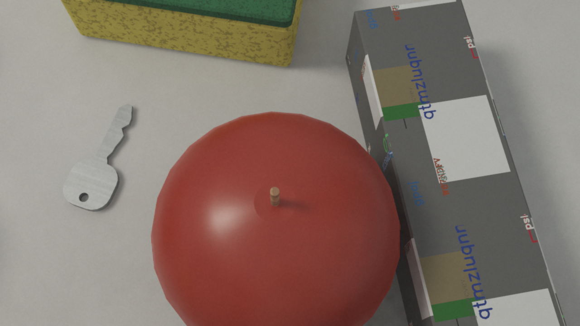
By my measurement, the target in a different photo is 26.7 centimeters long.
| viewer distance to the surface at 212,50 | 26.7 centimeters |
